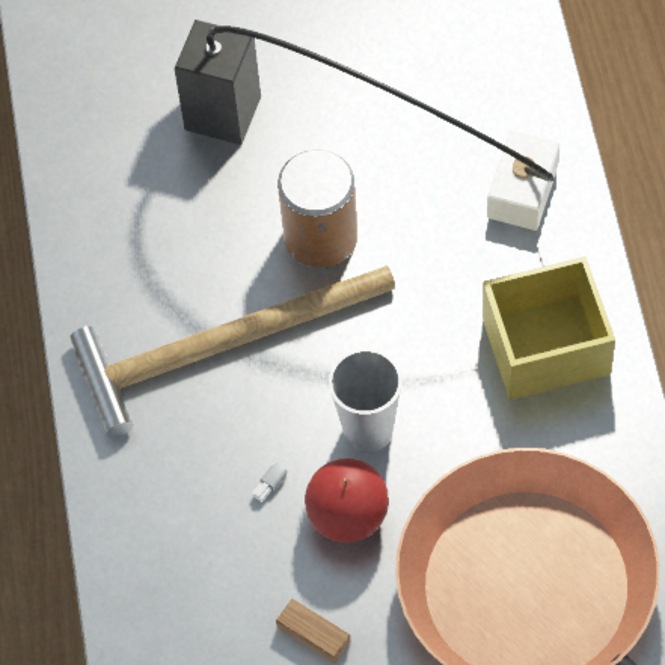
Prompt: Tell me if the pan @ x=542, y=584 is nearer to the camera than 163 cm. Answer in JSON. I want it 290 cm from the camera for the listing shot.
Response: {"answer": false}

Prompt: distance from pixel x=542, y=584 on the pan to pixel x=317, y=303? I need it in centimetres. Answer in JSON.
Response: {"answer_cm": 35}

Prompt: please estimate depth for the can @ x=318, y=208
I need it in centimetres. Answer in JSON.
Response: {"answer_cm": 234}

